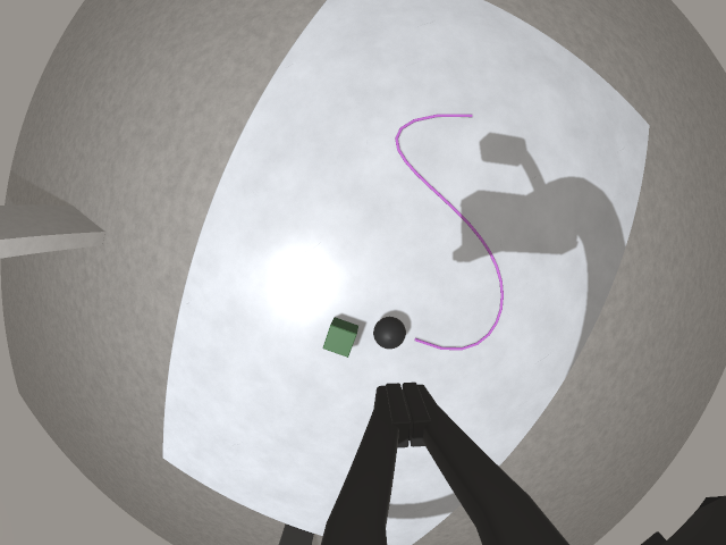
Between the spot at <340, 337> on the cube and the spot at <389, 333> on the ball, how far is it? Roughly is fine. About 6 centimetres, straight-line.
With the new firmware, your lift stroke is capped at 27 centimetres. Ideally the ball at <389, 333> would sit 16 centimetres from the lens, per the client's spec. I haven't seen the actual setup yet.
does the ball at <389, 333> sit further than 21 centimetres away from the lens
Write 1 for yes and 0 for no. 1
